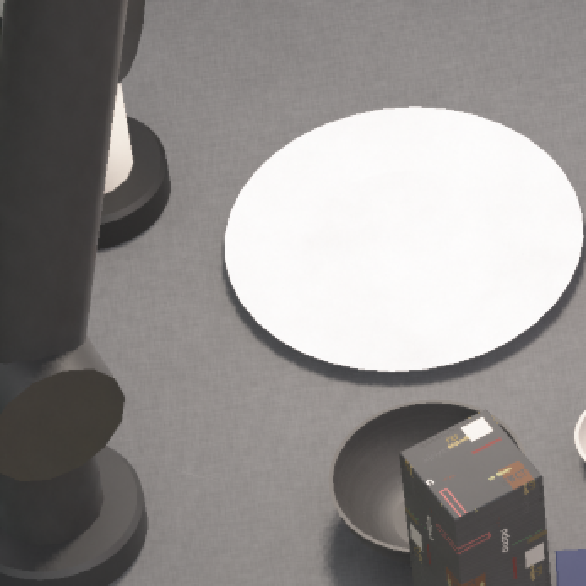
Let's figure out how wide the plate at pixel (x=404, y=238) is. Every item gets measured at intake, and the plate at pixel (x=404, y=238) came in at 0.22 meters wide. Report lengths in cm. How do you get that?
True size = 22.0 cm (as stated)
So the width is 22.0 cm.
